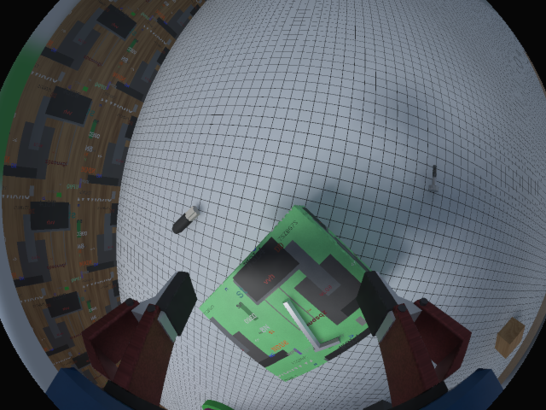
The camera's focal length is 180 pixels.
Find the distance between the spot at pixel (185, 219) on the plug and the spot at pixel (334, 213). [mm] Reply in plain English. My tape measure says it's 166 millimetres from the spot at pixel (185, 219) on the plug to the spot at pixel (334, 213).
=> Taking depth into account, the spot at pixel (185, 219) on the plug and the spot at pixel (334, 213) are 166 millimetres apart.
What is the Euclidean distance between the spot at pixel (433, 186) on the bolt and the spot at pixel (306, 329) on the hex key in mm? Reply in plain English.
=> A string stretched from the spot at pixel (433, 186) on the bolt to the spot at pixel (306, 329) on the hex key would measure 173 millimetres.
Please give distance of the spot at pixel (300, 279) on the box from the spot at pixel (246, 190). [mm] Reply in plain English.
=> The straight-line distance between the spot at pixel (300, 279) on the box and the spot at pixel (246, 190) is 111 millimetres.
